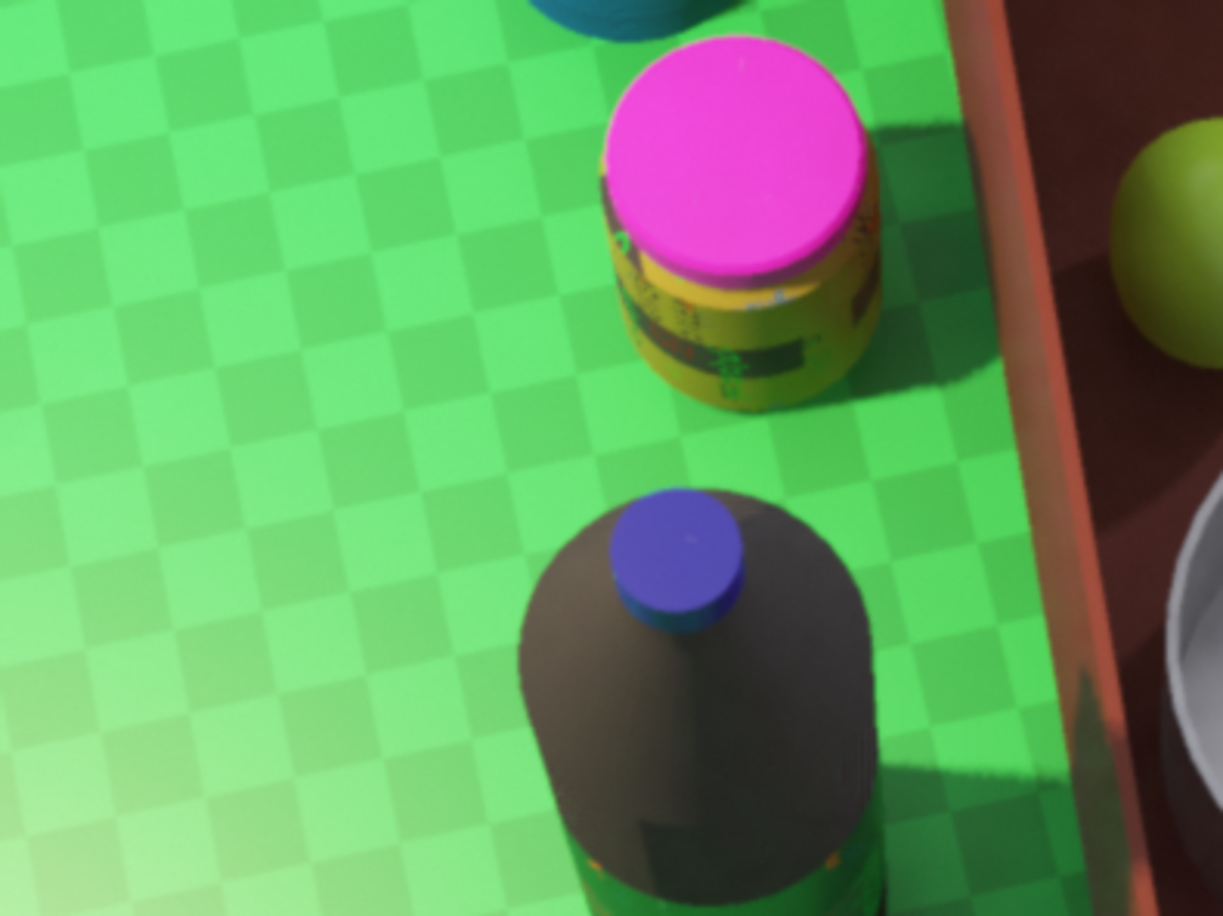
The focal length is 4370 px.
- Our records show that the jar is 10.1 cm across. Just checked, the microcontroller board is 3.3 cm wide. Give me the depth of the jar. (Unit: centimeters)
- That's 159.7 cm.
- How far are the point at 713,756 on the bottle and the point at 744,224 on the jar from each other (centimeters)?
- Straight line: 32 cm.
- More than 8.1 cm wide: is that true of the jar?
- Yes.
